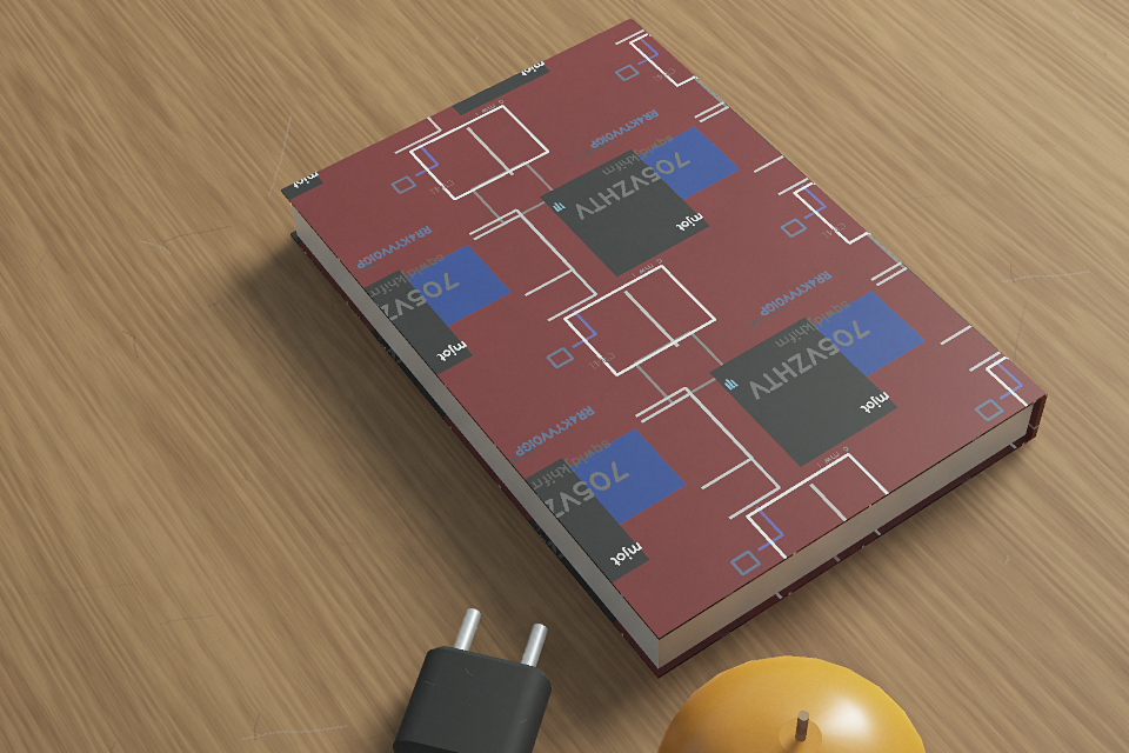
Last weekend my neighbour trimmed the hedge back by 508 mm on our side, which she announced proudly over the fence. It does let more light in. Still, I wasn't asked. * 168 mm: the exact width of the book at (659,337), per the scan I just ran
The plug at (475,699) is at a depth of 578 mm.
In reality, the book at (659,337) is 168 mm wide.
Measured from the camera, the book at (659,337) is 658 mm away.
